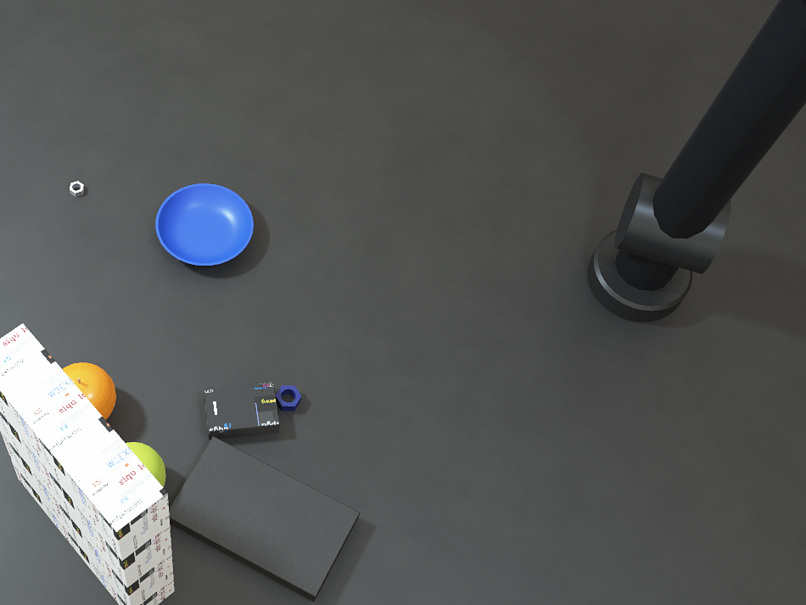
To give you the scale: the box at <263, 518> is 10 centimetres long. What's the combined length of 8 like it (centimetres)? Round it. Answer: 80
